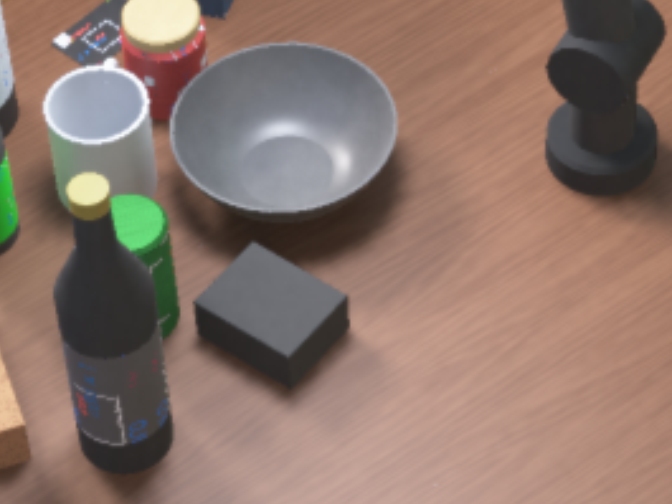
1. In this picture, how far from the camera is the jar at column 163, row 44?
2.48 meters
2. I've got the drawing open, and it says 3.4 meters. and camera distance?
3.4 meters
